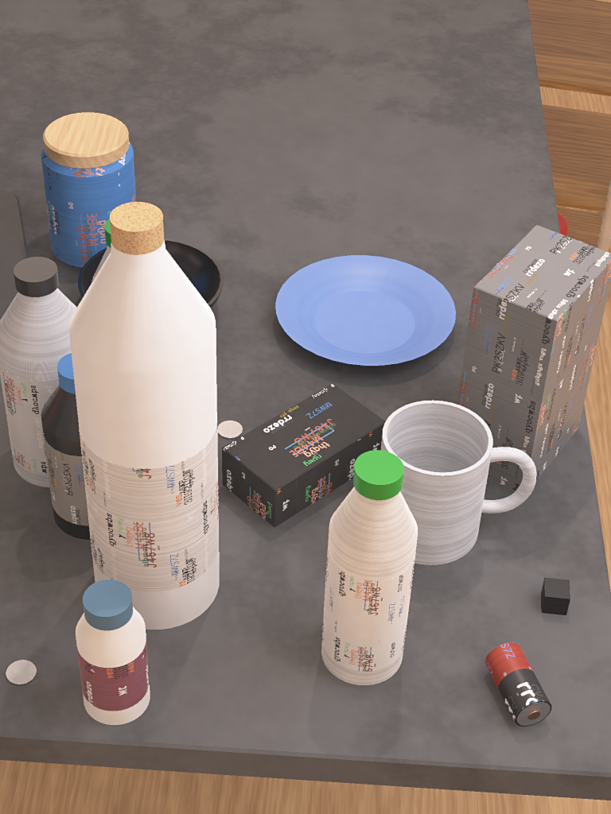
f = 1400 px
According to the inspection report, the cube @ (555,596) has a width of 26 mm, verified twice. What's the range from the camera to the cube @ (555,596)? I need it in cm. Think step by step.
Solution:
Actual span: about 2.6 cm (from the question)
Endpoints: (541, 595), (570, 597)
Span in the image = sqrt((570 - 541)^2 + (597 - 595)^2) = 29 px
Depth = focal length * actual span / span in the image = 1400 * 2.6 / 29 = 125.5 cm
